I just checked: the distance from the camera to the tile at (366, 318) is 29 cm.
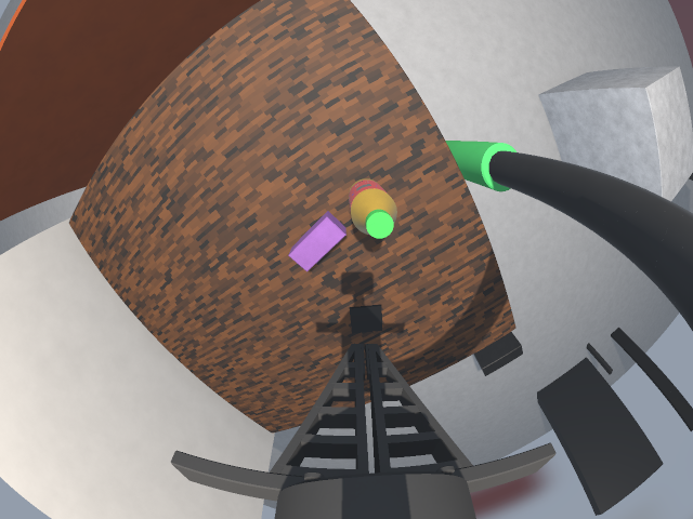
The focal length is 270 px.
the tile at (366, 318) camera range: 29 cm
